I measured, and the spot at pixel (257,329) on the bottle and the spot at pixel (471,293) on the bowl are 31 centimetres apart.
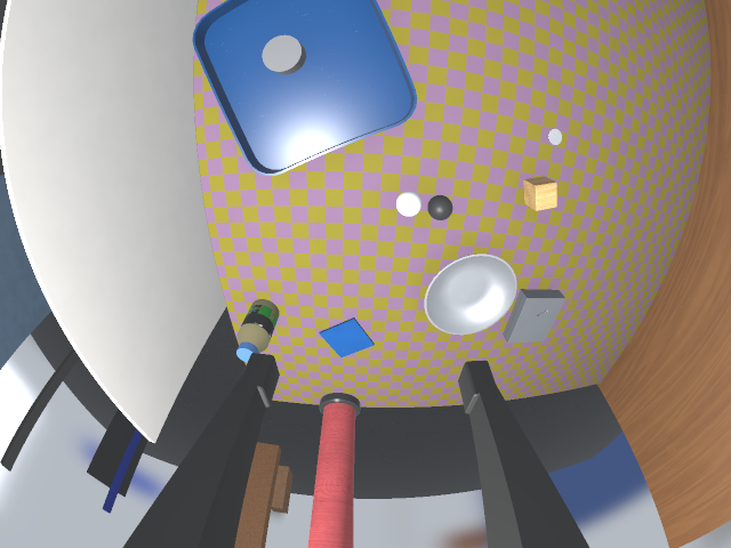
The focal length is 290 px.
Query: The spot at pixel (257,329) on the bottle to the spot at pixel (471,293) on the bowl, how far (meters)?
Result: 0.31m.
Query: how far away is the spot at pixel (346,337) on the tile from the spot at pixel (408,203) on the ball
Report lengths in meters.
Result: 0.241m.
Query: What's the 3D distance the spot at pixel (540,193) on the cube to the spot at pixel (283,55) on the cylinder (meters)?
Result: 0.33m.
